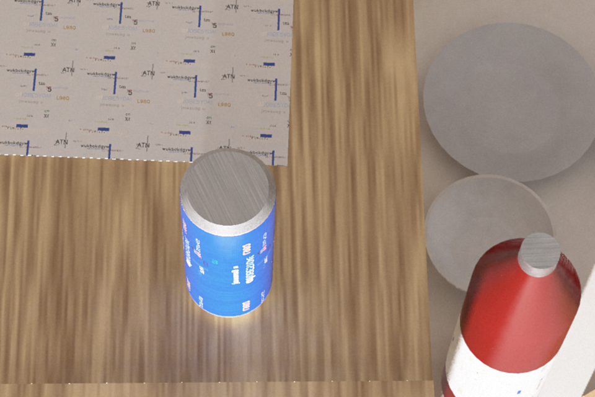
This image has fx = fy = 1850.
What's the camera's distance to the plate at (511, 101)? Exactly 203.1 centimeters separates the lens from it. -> 203.1 centimeters
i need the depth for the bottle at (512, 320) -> roughly 162.8 centimeters
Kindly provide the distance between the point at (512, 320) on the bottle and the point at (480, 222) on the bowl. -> roughly 35.2 centimeters
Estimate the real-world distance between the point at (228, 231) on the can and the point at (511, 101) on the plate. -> roughly 93.9 centimeters
